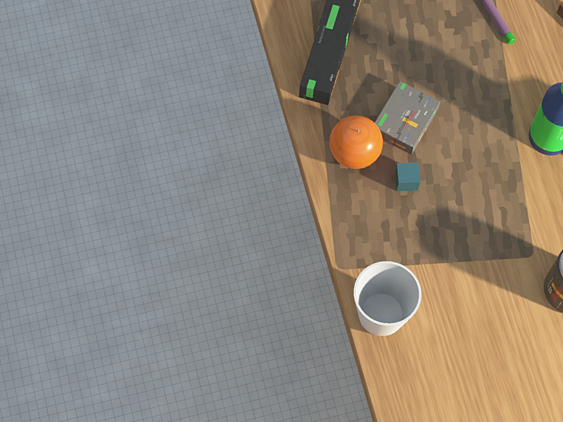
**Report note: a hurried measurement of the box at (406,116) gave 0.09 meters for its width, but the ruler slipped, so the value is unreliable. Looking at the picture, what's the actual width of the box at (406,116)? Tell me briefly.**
Edge to edge, the box at (406,116) spans 0.07 meters.

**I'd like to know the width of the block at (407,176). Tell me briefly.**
For the block at (407,176), the width is 0.03 meters.

